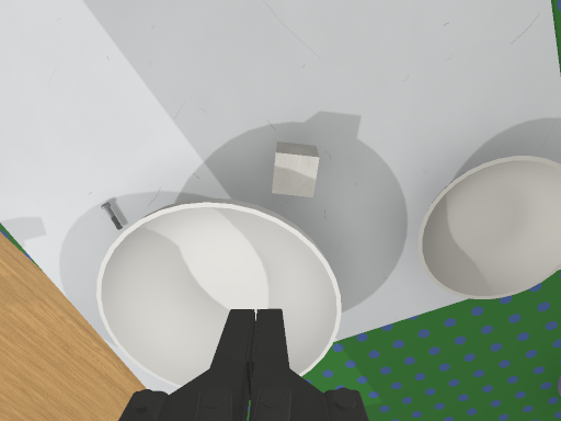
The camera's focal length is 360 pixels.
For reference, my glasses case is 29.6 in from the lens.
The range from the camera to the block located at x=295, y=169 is 8.7 in.
